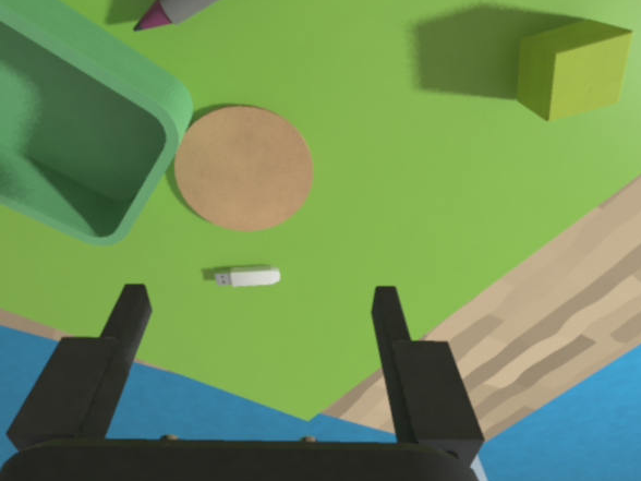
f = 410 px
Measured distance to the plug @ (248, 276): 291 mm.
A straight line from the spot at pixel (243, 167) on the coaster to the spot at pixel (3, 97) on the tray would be 132 mm long.
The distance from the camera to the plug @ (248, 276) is 291 mm.
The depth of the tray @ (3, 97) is 205 mm.
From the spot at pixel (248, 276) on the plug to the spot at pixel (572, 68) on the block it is 219 mm.
